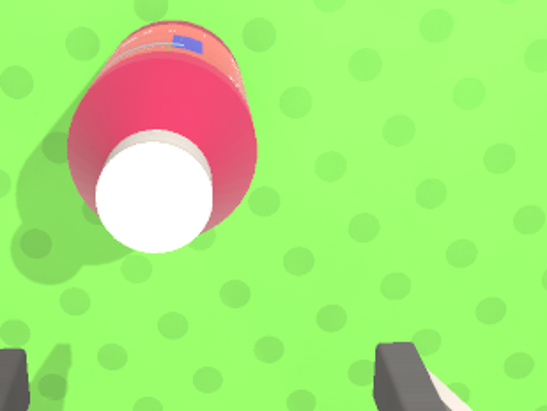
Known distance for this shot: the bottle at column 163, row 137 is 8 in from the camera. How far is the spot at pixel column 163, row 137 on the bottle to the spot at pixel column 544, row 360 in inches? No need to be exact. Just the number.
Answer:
10
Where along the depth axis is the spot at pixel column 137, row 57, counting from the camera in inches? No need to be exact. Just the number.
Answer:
9
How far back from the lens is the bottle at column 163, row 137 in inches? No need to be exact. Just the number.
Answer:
8
